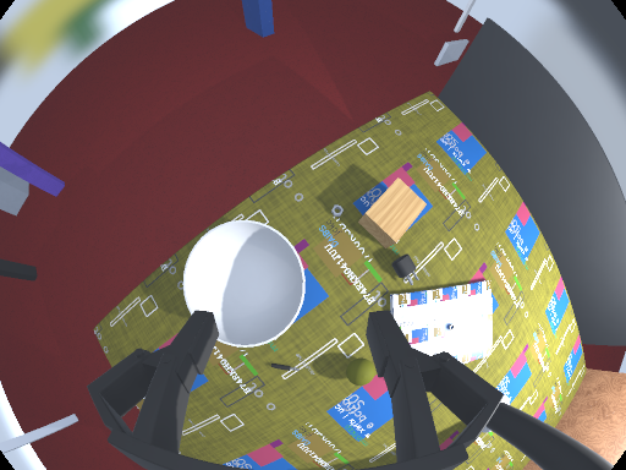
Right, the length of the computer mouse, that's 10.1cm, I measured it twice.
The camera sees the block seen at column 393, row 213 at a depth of 33.2cm.
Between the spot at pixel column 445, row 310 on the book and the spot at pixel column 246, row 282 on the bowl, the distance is 32.5cm.
